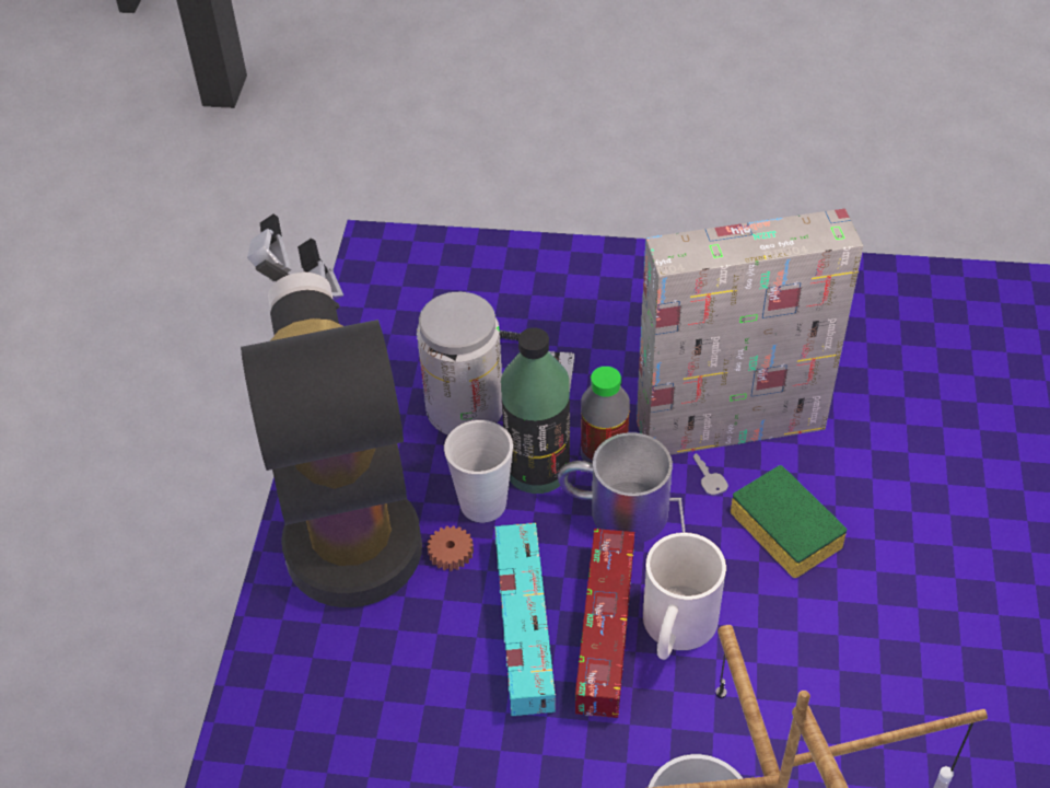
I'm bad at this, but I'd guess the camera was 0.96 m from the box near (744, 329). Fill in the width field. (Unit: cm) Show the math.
Distance from the camera ≈ 147.7 cm
Edges: (640, 348), (848, 318)
Apparent size = √((848 − 640)² + (348 − 318)²) = 210 px
Focal length ≈ 1460 px
Physical size = distance from the camera × apparent size / focal length = 147.7 × 210 / 1460 = 21.2 cm
